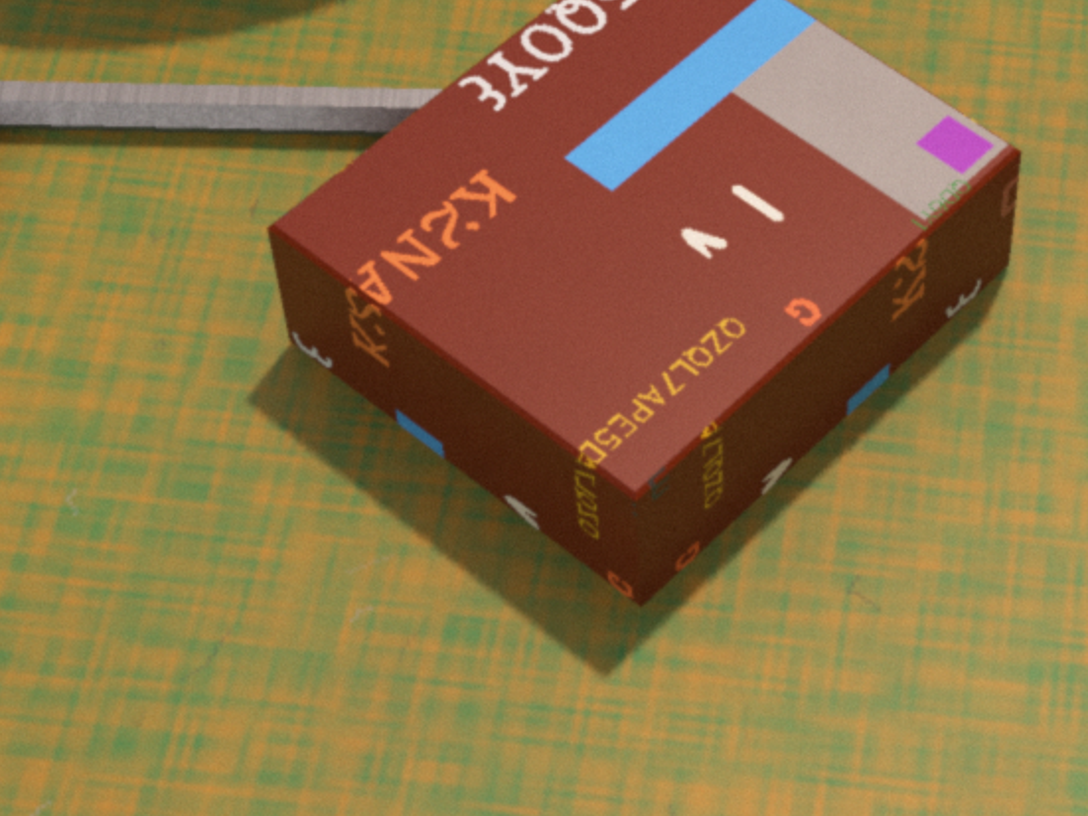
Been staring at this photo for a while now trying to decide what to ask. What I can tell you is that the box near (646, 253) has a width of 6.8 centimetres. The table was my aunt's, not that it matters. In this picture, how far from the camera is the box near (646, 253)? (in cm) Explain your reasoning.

Actual size = 6.8 cm, as given
Endpoints: (426, 443), (856, 43)
Apparent size = √((856 − 426)² + (443 − 43)²) = 587 px
Focal length ≈ 3050 px
Depth = focal length × actual size ÷ apparent size = 3050 × 6.8 ÷ 587 = 35.3 cm
